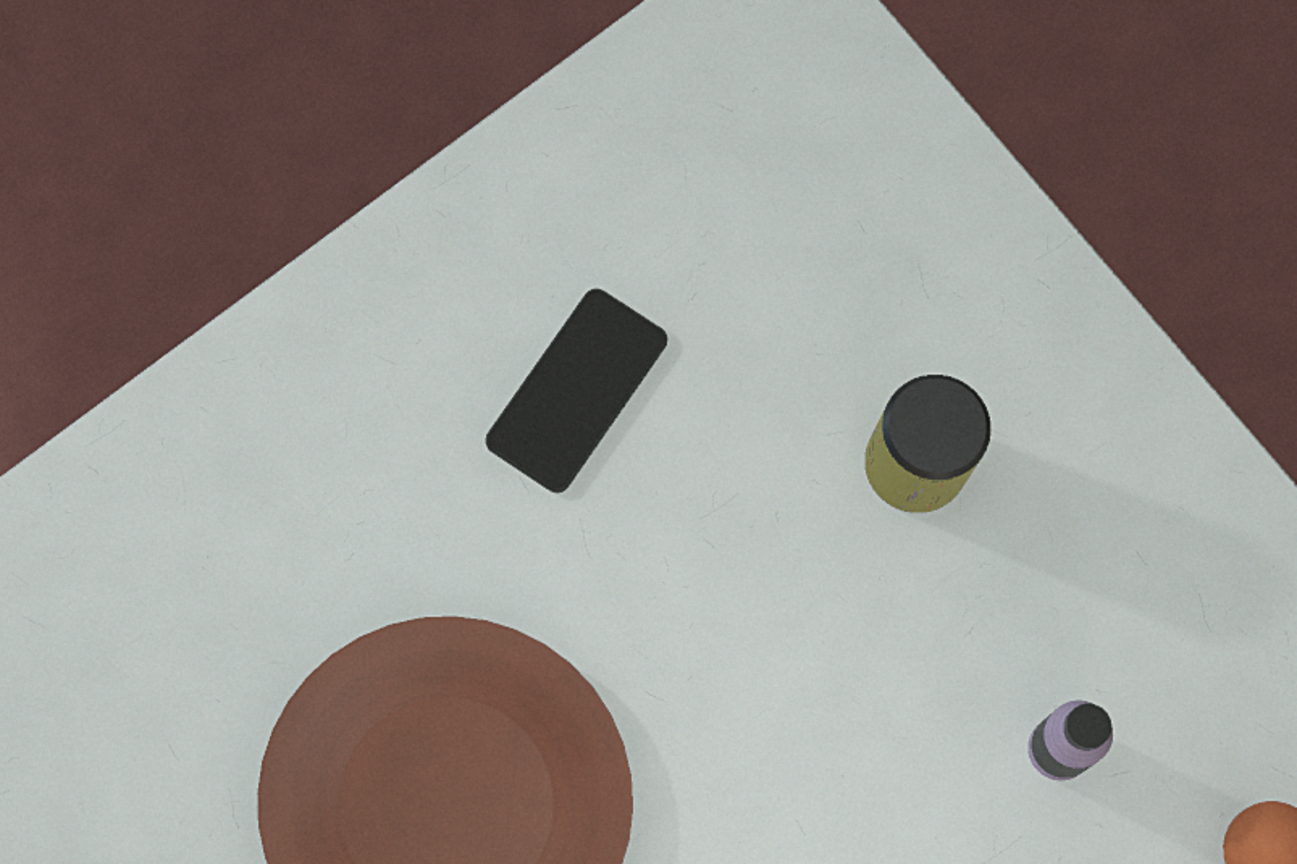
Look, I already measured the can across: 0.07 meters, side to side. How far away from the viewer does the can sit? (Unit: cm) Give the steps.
Real span ≈ 7.0 cm (from the question)
Edge pixels: (879, 419), (974, 467)
Span in the image = √((974 − 879)² + (467 − 419)²) = 106 px
Focal length ≈ 3000 px
Distance from the camera = focal length × real span / span in the image = 3000 × 7.0 / 106 = 198.1 cm
